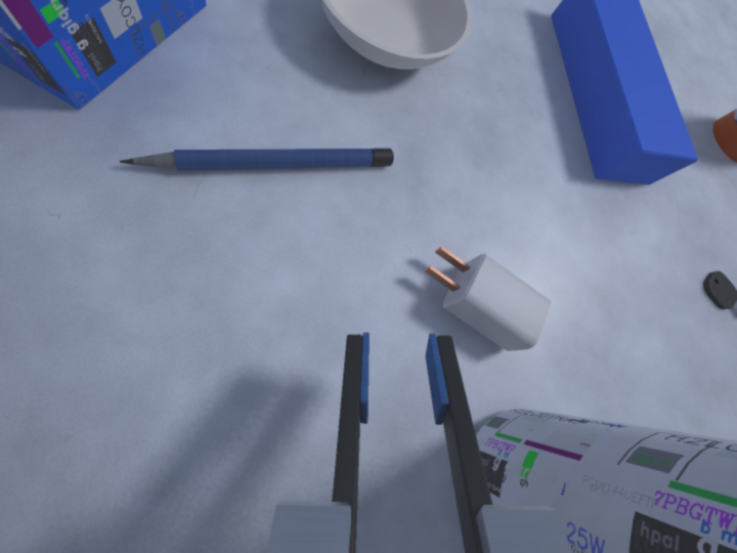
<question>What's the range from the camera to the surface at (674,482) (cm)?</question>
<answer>8 cm.</answer>
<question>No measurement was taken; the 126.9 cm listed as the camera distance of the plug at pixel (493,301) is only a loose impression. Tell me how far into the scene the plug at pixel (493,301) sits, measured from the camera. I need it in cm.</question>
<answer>15.4 cm.</answer>
